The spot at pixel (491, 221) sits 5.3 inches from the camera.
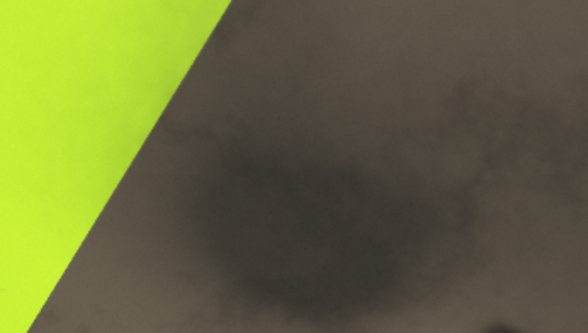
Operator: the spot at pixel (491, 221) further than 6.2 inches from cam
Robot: no
